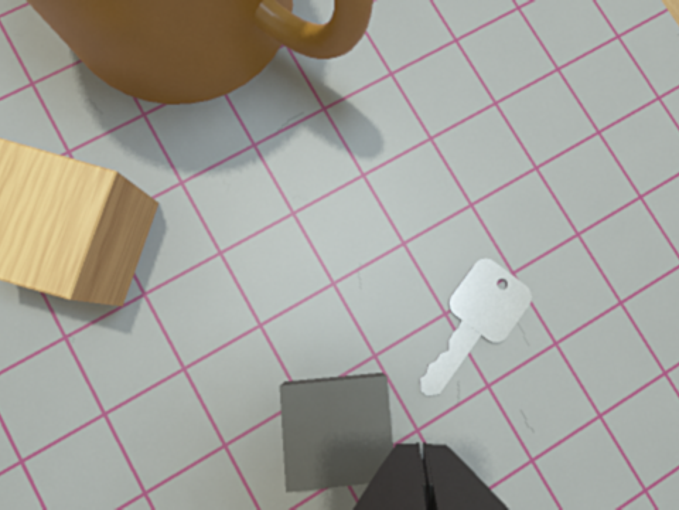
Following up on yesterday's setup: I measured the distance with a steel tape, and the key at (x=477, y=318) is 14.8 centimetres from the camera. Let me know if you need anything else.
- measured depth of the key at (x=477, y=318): 14.8 centimetres
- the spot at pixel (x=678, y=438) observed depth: 14.6 centimetres
